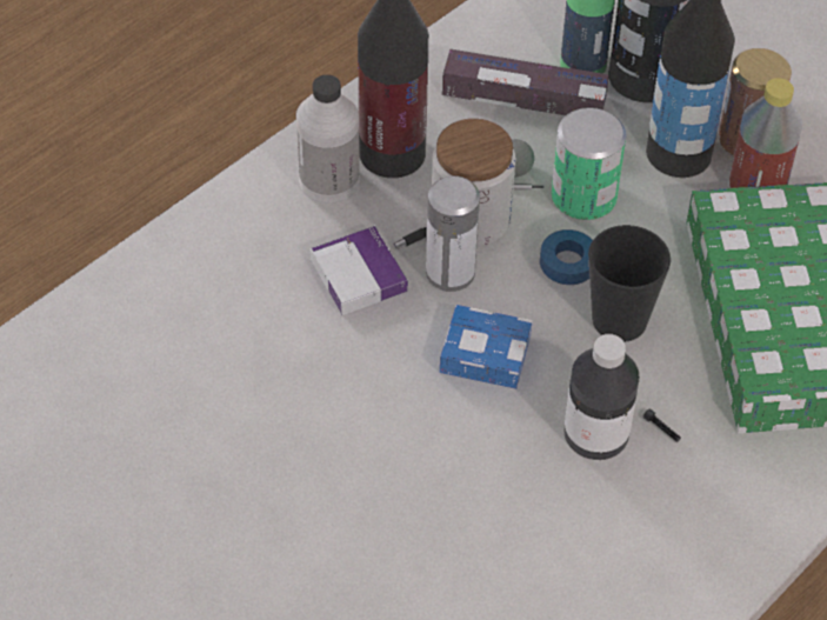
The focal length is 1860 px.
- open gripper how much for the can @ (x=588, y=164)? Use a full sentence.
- The can @ (x=588, y=164) measures 0.07 m across.
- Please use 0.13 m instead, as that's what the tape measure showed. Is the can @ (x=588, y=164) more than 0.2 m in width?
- no
